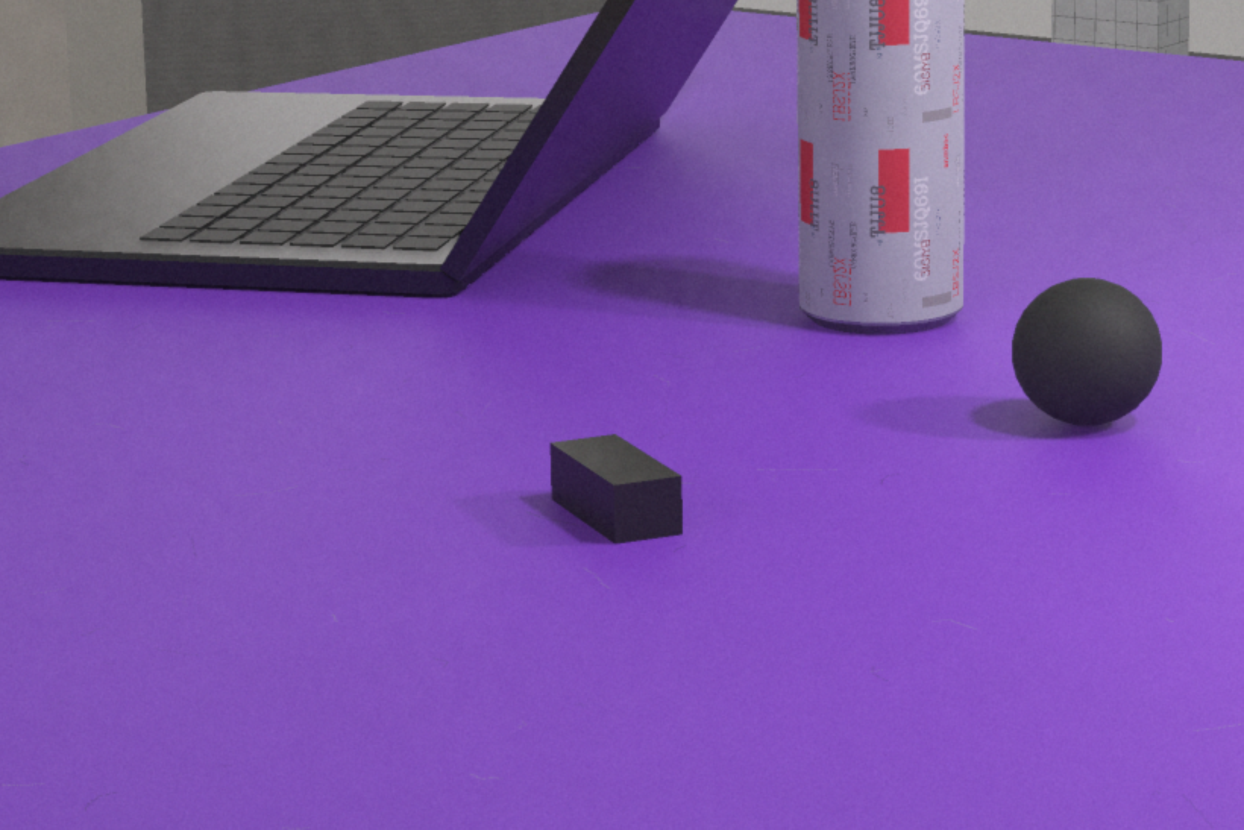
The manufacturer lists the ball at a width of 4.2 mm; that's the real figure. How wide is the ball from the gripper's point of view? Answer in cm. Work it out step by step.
4.2 mm can't be right, so I'll go by the picture.
Depth ~ 100.8 cm
Opposite edges: (1012, 352), (1161, 352)
Apparent span = 1161 - 1012 = 149 px
Focal length ~ 3520 px
Physical span = depth * apparent span / focal length = 100.8 * 149 / 3520 = 4.3 cm
